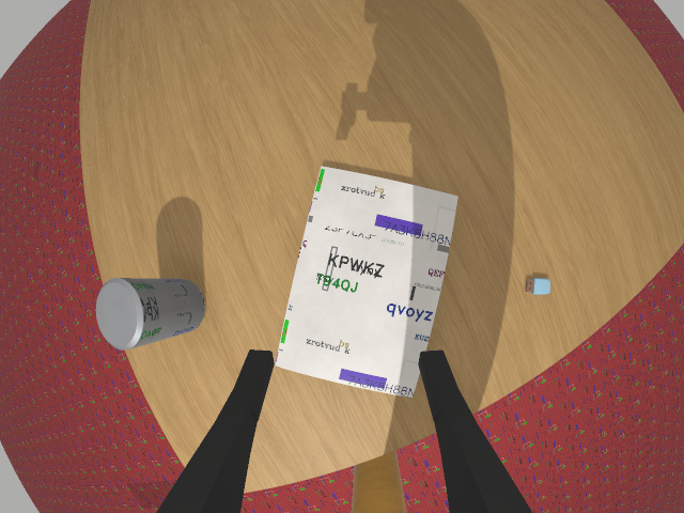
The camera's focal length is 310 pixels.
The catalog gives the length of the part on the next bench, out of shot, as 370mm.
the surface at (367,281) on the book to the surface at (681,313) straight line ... 2347mm
